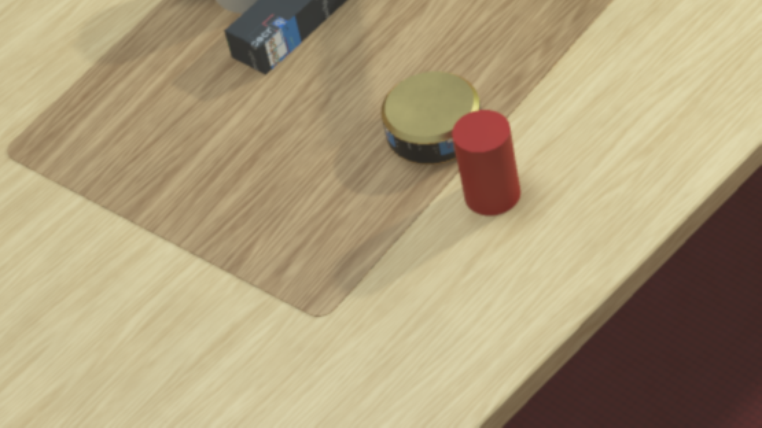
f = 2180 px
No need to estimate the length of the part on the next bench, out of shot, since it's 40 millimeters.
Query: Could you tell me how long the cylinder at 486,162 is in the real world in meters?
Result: 0.09 metres
